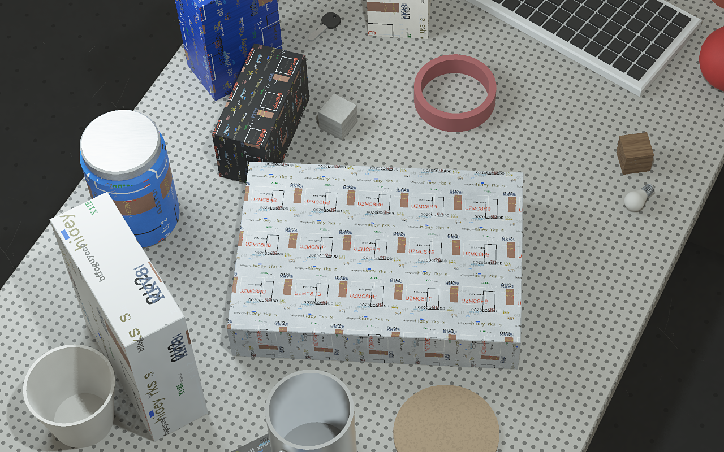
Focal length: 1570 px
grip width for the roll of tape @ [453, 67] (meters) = 0.1
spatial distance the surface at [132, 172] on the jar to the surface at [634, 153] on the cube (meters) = 0.5
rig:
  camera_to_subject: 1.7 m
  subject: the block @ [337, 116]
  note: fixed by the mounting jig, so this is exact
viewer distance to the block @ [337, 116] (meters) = 1.7
